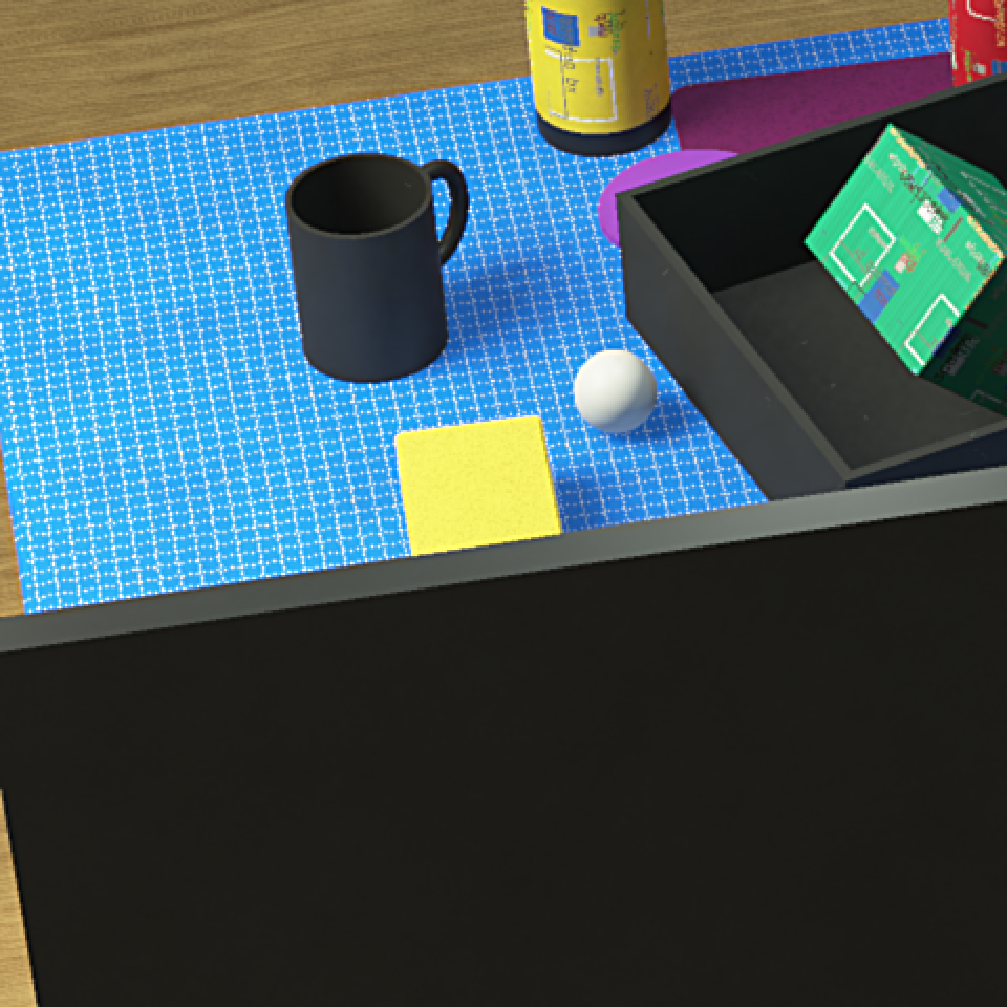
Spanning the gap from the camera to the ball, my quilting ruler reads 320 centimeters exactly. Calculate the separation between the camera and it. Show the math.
Depth ≈ 320.0 cm (from the question)
There's nothing to calculate: the depth is 320.0 cm.
